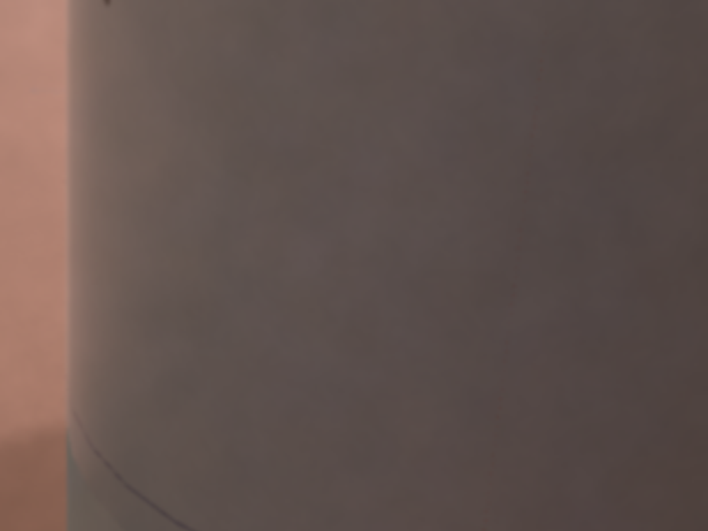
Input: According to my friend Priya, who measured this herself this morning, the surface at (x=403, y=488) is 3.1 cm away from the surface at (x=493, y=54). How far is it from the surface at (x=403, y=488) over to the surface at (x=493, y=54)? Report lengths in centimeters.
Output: 3.1
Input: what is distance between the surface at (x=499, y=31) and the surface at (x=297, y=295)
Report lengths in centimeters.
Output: 2.3
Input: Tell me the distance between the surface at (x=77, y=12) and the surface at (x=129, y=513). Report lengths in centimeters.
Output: 3.7
